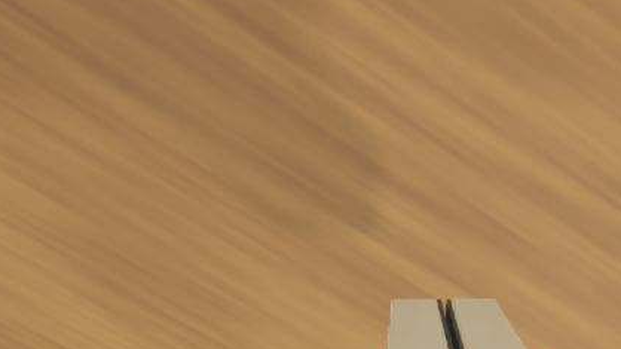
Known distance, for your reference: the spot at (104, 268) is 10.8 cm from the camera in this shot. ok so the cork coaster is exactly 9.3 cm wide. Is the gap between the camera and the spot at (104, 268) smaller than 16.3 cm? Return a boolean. True
